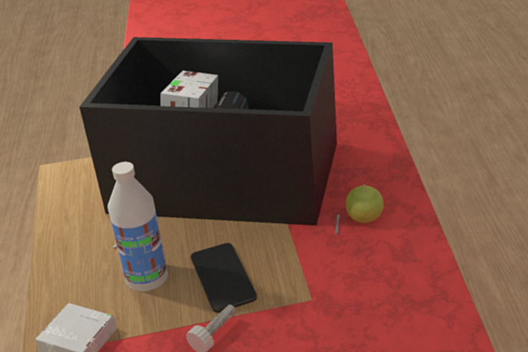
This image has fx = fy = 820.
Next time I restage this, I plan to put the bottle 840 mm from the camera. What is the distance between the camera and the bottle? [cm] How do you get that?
Actual size ≈ 6.6 cm
Edges: (113, 231), (157, 221)
Size in the image = √((157 − 113)² + (231 − 221)²) = 45 px
Depth = focal length × actual size / size in the image = 820 × 6.6 / 45 = 120.3 cm
